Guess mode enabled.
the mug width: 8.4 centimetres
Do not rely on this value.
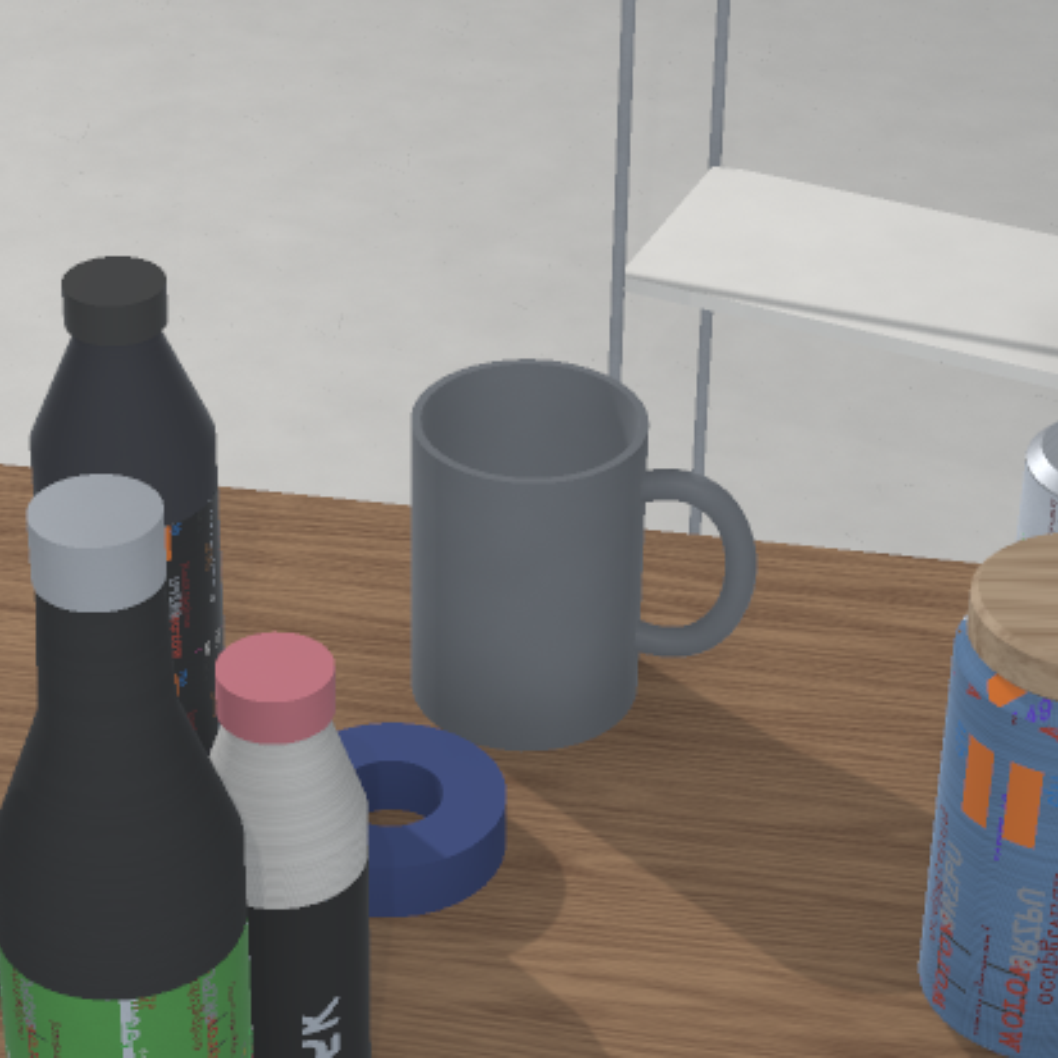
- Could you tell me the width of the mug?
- 10.7 centimetres
